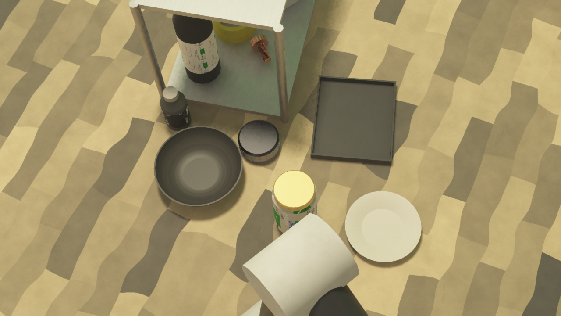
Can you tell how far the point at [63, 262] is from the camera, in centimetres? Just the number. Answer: 156
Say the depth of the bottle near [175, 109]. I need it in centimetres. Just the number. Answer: 161
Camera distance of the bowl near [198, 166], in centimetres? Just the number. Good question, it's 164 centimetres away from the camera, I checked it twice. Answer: 164
